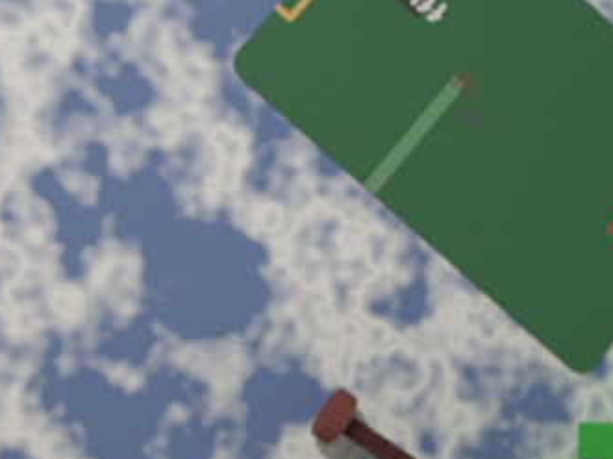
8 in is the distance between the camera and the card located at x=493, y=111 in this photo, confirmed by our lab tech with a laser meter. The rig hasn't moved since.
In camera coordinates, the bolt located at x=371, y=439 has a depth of 7 in.
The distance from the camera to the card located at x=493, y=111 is 8 in.
